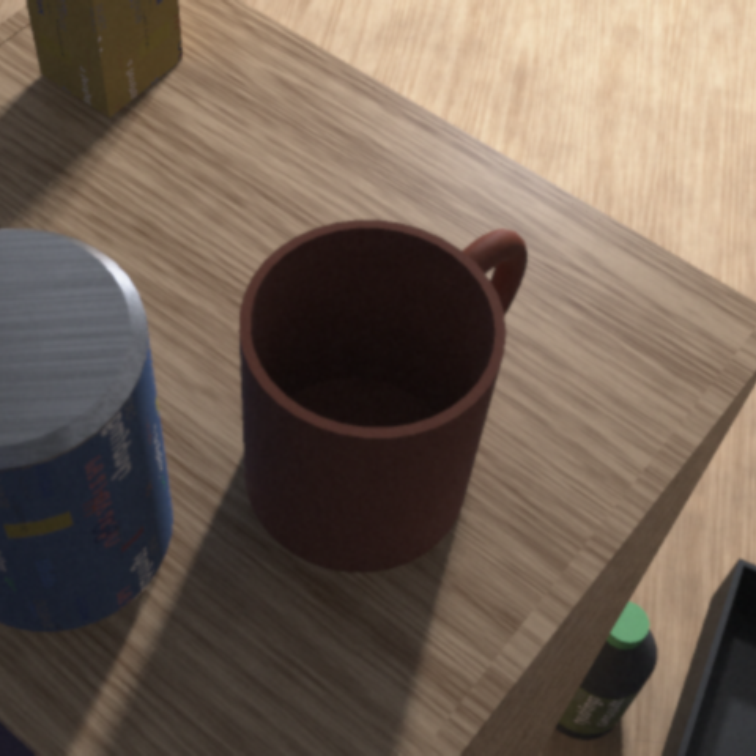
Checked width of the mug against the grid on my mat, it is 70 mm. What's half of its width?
35 mm.
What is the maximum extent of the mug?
Roughly 110 mm.
